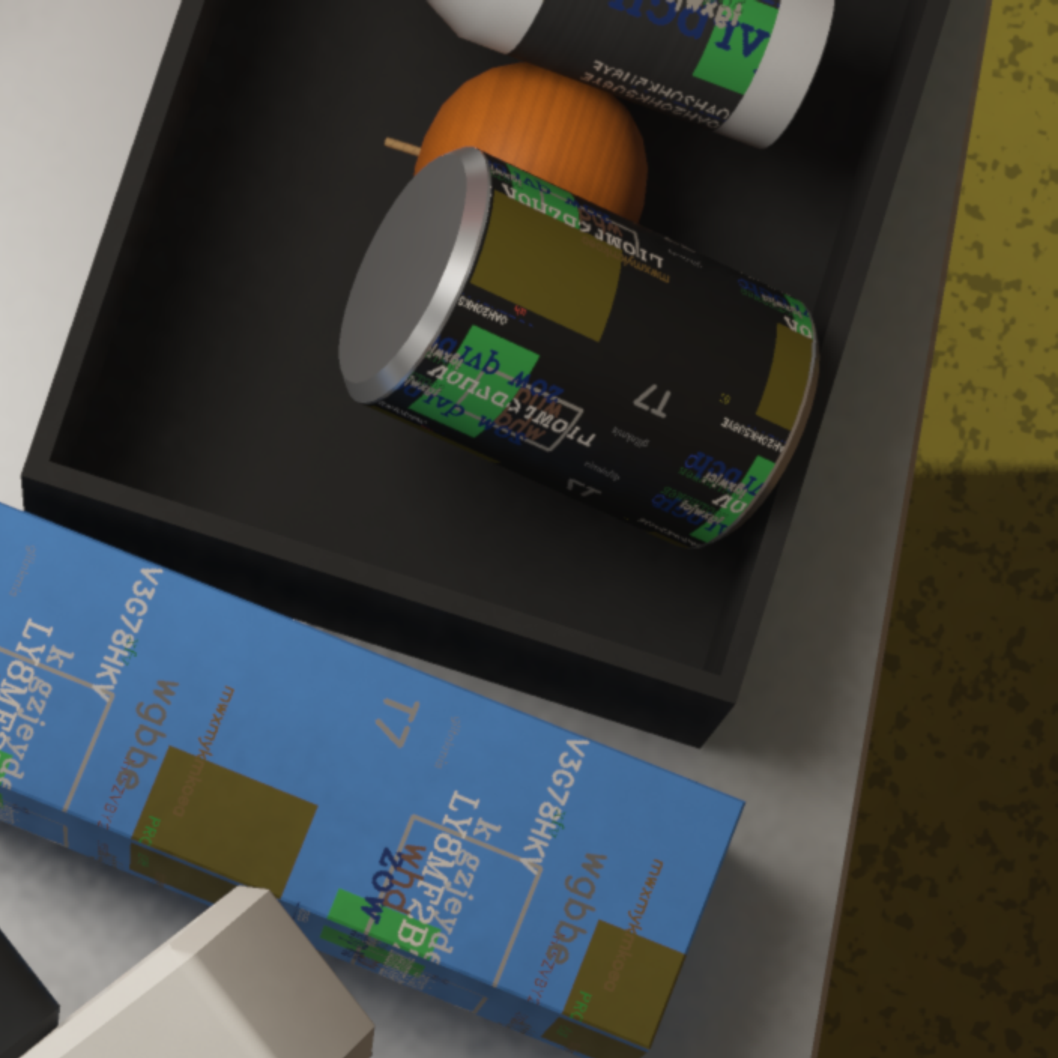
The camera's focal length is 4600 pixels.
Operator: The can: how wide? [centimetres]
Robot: 7.3cm
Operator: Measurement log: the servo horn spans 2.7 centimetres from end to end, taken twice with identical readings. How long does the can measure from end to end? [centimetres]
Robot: 12.6cm
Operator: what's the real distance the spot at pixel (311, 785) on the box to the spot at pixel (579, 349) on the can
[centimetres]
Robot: 13.6cm
